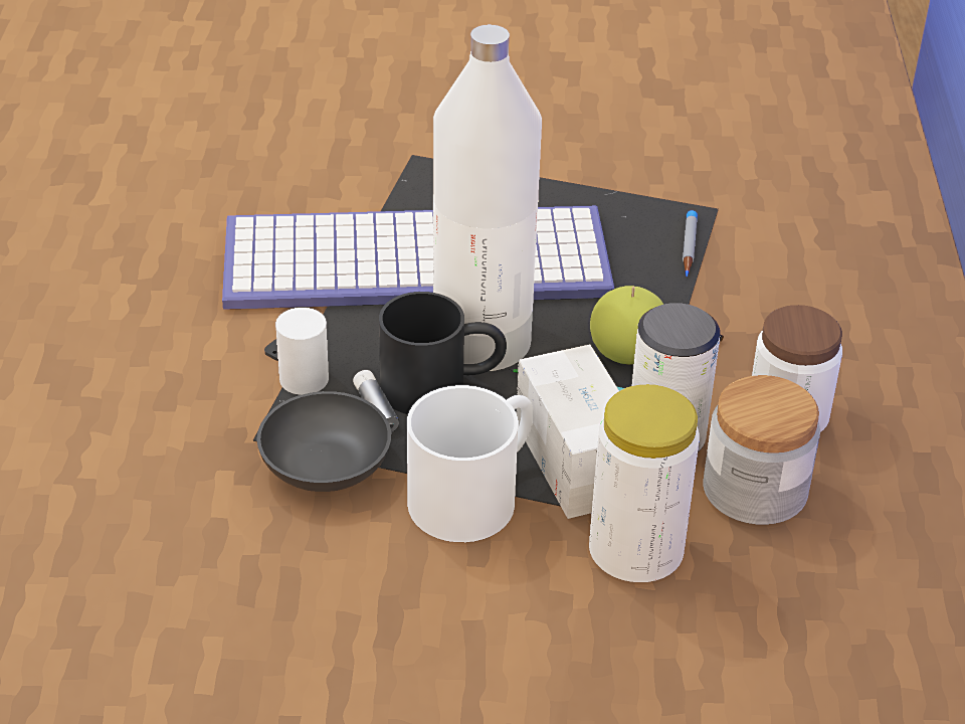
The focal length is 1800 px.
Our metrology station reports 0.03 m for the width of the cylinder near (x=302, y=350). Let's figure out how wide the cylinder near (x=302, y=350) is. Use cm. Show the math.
True size ≈ 3.0 cm (your figure)
Answer: 3.0 cm
